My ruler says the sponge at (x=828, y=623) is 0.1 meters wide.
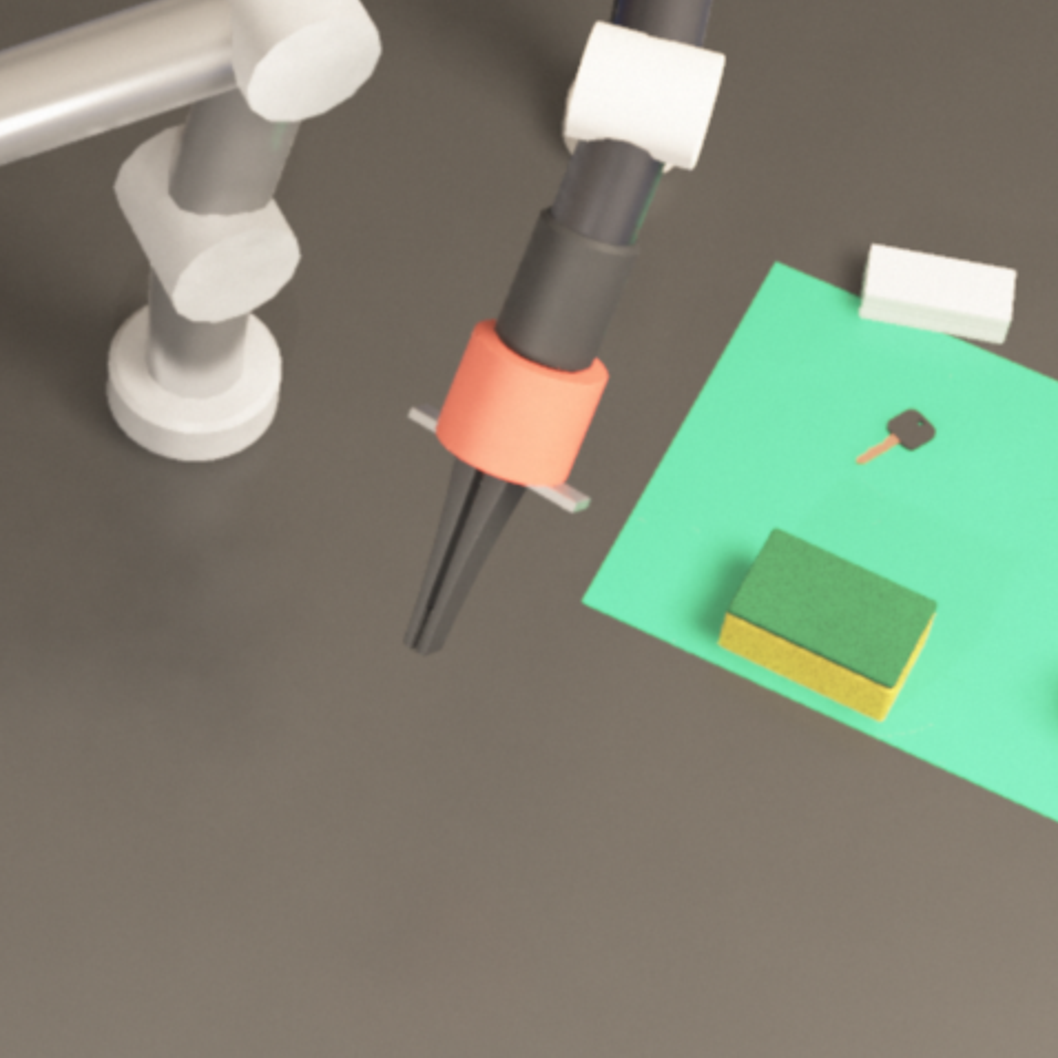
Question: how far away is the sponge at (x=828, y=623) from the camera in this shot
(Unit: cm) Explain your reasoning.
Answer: Real span ≈ 10.0 cm, as given
Edge pixels: (742, 583), (912, 663)
Apparent span = √((912 - 742)² + (663 - 583)²) = 188 px
Focal length ≈ 3980 px
Depth = focal length × real span / apparent span = 3980 × 10.0 / 188 = 211.7 cm
